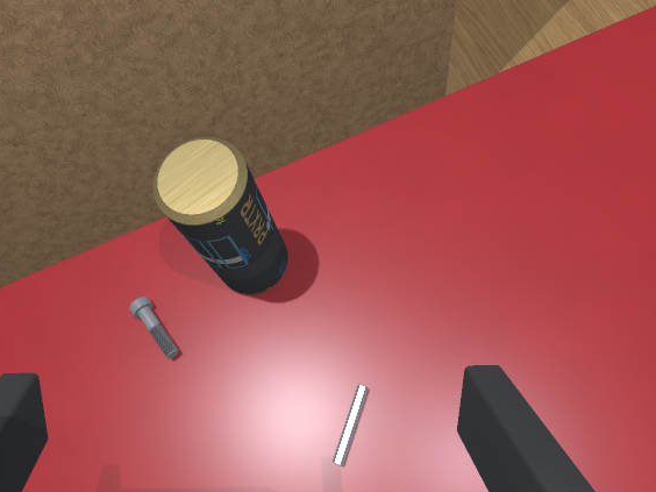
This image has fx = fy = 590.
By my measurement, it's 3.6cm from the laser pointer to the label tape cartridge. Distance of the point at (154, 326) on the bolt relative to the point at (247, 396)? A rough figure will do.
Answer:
8cm
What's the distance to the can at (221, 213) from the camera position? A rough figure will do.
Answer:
31cm
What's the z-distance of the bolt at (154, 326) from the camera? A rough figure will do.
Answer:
41cm
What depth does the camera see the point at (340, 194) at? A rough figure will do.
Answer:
45cm
